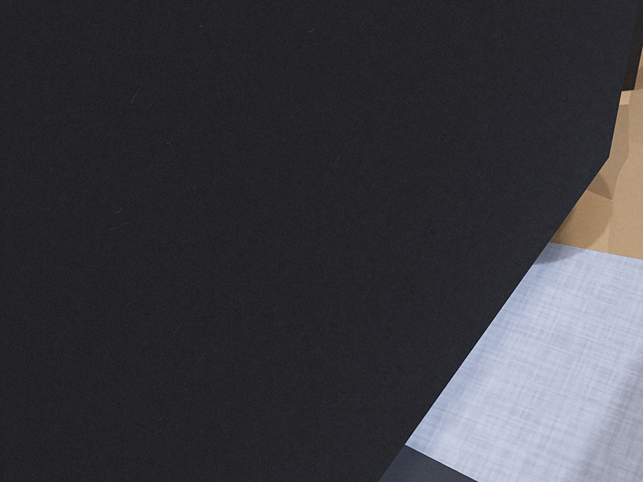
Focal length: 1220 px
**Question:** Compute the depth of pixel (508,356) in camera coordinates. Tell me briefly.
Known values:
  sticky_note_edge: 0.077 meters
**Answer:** It's about 0.694 meters away.

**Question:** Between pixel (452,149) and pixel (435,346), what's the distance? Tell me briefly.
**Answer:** 0.109 meters

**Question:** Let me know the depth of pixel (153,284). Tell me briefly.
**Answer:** Pixel (153,284) sits about 0.293 meters away.

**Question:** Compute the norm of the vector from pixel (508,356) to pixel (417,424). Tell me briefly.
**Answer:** 0.169 meters

